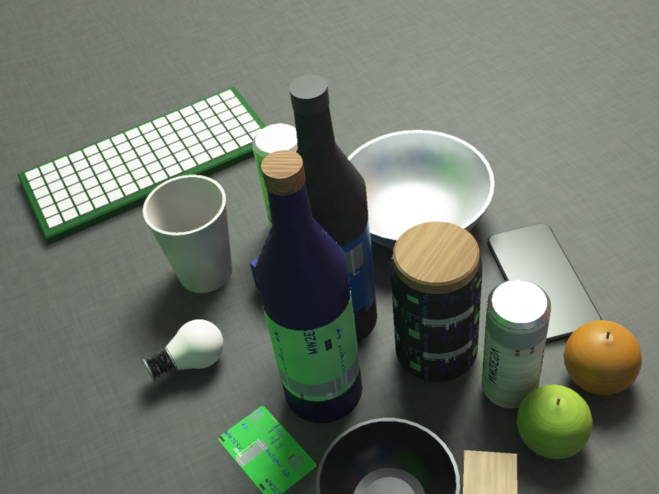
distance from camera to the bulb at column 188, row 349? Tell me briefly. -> 84cm, roughly.
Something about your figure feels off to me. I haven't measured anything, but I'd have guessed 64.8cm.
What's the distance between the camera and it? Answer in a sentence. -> Its depth is about 84cm.
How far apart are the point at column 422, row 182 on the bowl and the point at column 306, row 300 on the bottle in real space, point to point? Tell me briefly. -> About 37.1cm.
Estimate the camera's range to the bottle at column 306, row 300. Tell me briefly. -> 67.8cm from the camera.
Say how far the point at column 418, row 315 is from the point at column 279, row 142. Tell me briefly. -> 24.9cm or so.
